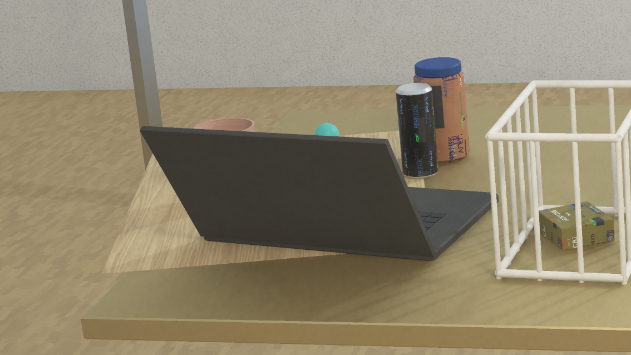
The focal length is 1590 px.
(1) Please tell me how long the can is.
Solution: 0.5 ft
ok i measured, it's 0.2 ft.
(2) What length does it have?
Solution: 0.2 ft
